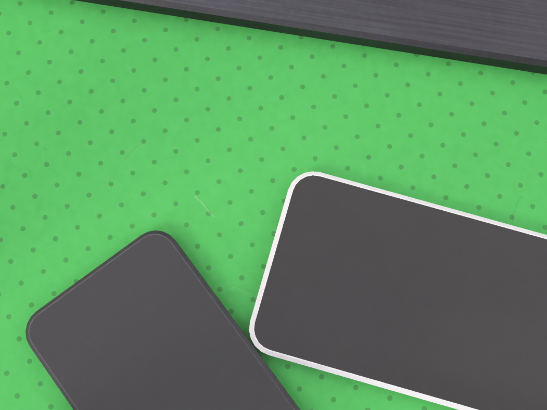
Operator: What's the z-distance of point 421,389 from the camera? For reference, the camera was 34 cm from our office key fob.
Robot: 32.4 cm, roughly.
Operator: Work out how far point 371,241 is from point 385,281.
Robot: About 1.7 cm, straight-line.
